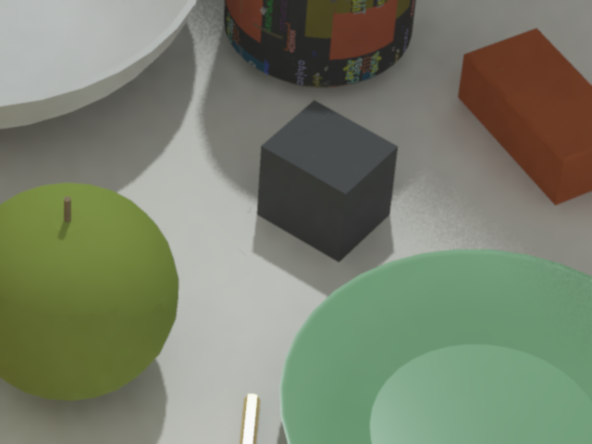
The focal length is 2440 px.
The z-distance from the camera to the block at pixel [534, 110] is 95.2 centimetres.
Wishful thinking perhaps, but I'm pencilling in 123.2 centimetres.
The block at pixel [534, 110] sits 95.2 centimetres from the camera.
